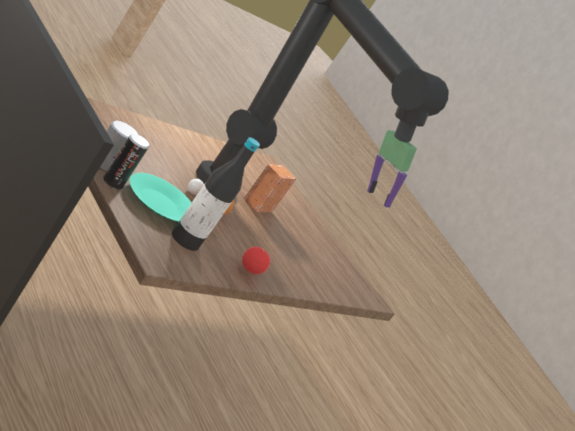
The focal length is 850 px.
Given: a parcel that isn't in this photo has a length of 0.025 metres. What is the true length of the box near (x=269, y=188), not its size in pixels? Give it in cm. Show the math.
Depth ≈ 242.3 cm
Edges: (254, 209), (284, 168)
Apparent size = √((284 - 254)² + (209 - 168)²) = 51 px
Real size = depth × apparent size / focal length = 242.3 × 51 / 850 = 14.5 cm
